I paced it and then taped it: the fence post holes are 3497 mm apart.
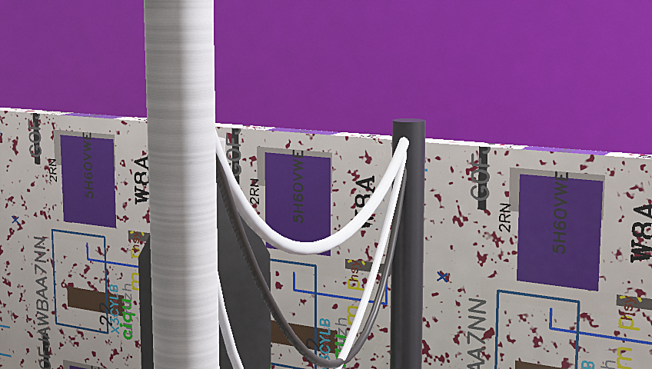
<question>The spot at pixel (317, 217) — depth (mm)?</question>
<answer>About 995 mm.</answer>
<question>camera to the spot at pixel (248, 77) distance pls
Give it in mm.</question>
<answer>About 4795 mm.</answer>
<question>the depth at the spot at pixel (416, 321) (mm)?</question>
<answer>About 730 mm.</answer>
